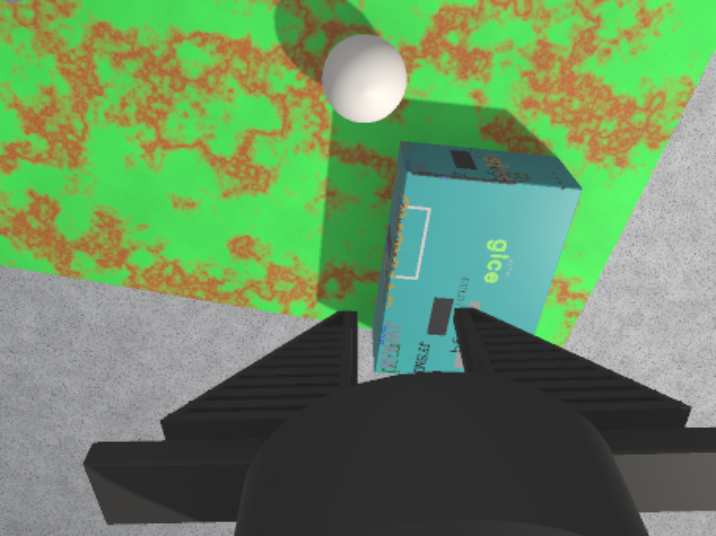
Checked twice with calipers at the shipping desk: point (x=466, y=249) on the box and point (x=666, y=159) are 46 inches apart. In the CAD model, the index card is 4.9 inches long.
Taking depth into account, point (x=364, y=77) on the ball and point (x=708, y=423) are 73 inches apart.
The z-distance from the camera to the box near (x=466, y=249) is 14 inches.
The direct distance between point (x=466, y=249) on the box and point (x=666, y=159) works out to 46 inches.
